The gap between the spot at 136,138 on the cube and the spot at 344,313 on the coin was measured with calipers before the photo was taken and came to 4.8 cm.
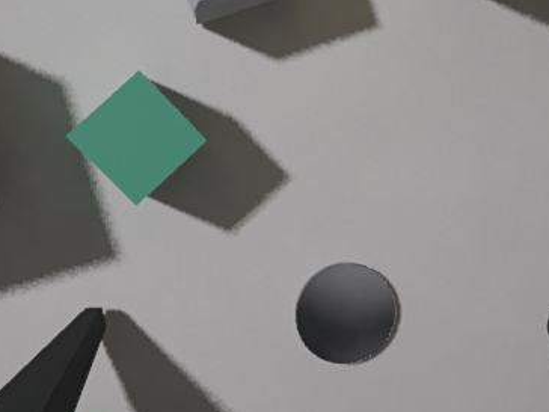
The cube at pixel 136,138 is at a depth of 9.4 cm.
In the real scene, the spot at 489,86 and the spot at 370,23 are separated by 2.5 cm, point to point.
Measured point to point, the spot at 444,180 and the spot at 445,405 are 4.3 cm apart.
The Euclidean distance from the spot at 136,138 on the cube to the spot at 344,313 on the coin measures 4.8 cm.
